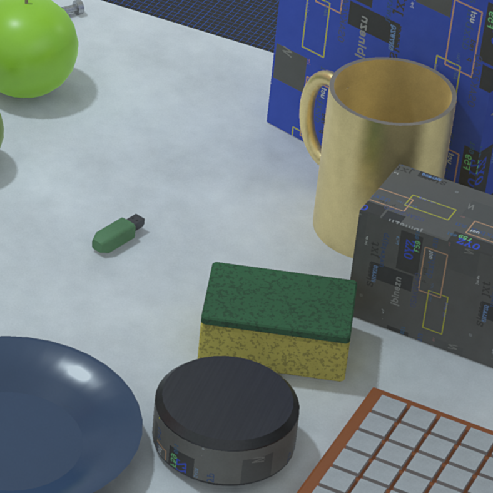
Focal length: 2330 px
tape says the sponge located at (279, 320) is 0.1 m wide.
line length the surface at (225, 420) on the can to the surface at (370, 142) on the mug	0.3 m.
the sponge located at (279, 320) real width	0.1 m.
